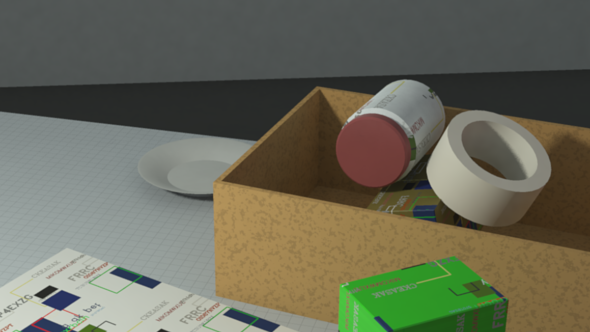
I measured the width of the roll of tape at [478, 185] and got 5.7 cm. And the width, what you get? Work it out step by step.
Actual size ≈ 5.7 cm (from the question)
No estimate is needed, so the answer is 5.7 cm.
